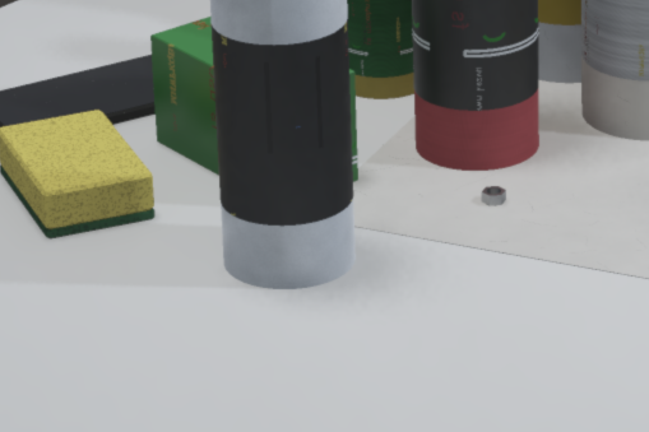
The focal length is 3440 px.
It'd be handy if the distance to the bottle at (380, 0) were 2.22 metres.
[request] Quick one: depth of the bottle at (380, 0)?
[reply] Somewhere near 2.15 metres.
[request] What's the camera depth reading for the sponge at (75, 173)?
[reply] About 2.02 metres from the camera.
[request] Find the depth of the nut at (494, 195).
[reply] Roughly 2.03 metres from the viewpoint.
